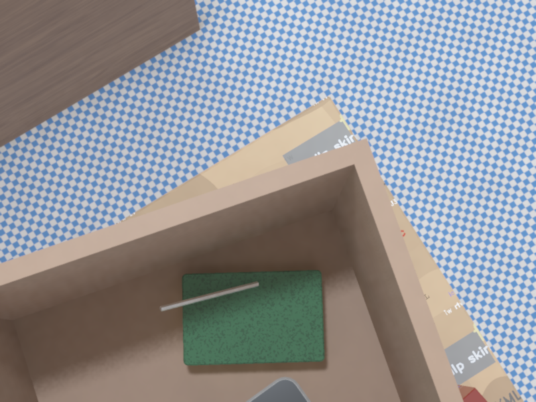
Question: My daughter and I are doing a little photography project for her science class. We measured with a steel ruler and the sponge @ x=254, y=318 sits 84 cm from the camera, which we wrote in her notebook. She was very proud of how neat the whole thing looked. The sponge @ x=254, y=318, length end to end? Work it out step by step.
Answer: Depth = 84.0 cm (from the question)
Endpoints: (182, 319), (322, 315)
Size in pixels = √((322 − 182)² + (319 − 315)²) = 140 px
Focal length ≈ 1070 px
Actual size = depth × size in pixels / focal length = 84.0 × 140 / 1070 = 11.0 cm
